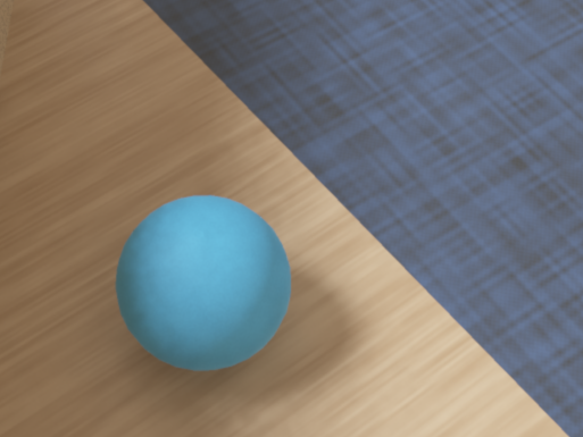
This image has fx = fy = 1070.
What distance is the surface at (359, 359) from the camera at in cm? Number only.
36.6
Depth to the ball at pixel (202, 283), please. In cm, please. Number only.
32
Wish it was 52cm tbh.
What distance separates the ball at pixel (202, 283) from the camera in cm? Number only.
32
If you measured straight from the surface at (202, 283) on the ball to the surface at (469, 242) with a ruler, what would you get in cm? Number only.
11.8
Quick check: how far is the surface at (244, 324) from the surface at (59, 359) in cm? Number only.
7.6
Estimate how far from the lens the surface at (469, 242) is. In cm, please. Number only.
39.4
